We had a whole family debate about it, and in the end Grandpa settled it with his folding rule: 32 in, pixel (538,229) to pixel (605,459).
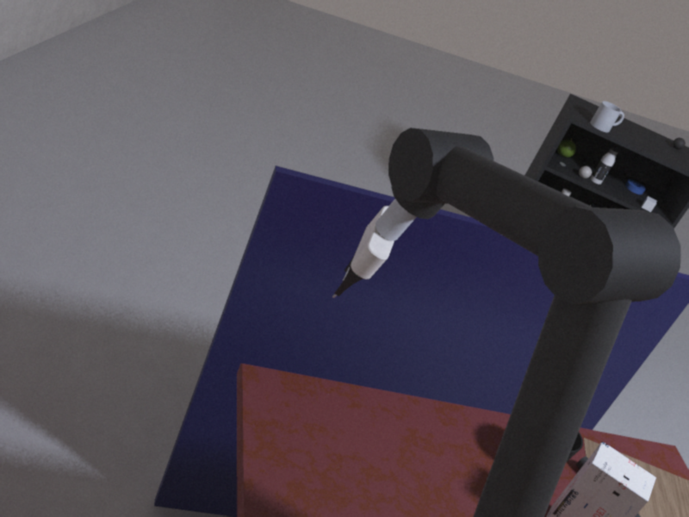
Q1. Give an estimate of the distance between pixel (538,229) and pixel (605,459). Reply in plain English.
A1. That's given as 32 in.

